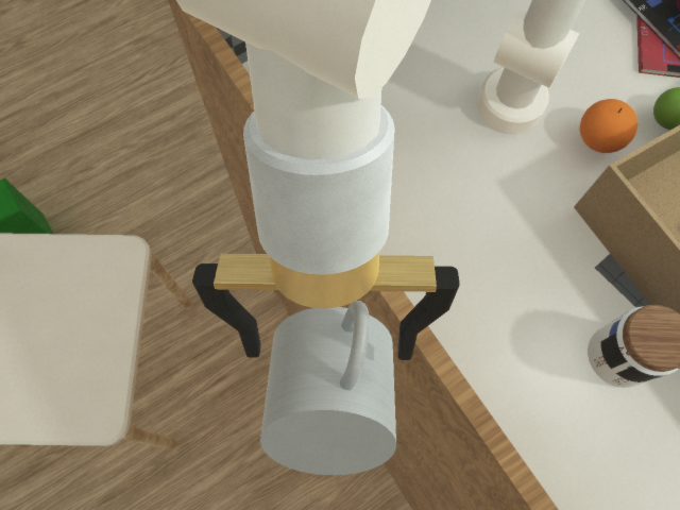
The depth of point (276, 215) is 11.2 in.
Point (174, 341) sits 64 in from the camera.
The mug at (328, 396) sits 14.4 in from the camera.
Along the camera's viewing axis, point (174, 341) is 64 in out.
